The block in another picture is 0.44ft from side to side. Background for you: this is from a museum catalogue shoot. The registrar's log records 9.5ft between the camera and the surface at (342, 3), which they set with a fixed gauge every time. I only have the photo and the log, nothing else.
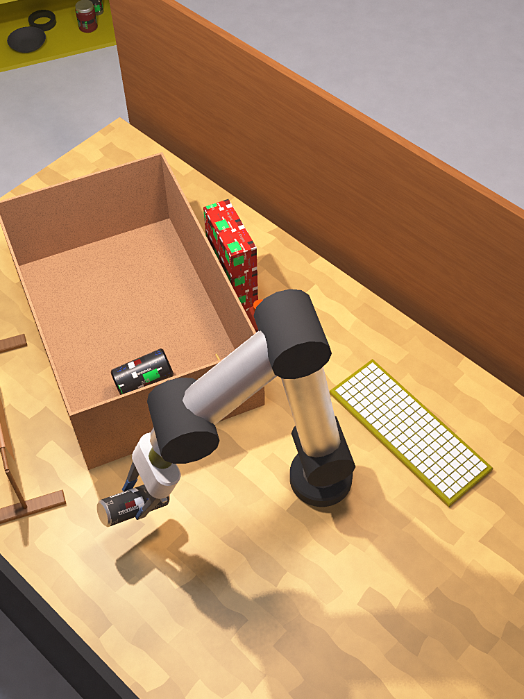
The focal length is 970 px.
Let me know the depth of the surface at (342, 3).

9.5ft, going by the figure you gave.

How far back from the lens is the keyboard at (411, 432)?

It's 4.9ft away.

